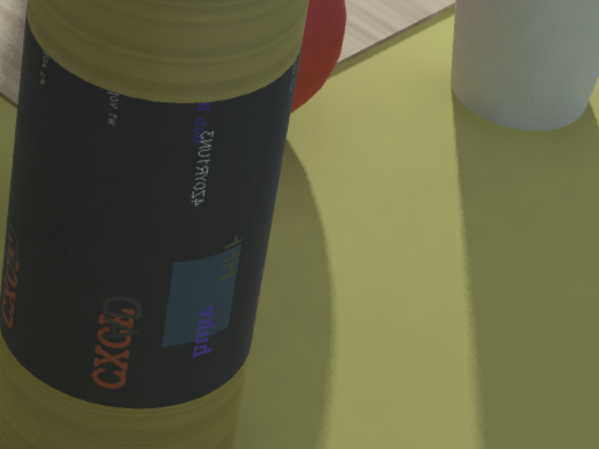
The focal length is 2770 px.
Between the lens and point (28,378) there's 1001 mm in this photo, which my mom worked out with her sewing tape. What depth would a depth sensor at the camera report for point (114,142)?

The depth is 918 mm.

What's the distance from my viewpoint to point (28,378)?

According to the information above, 1001 mm.

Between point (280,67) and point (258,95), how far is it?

Straight line: 12 mm.

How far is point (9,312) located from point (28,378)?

I get 25 mm.

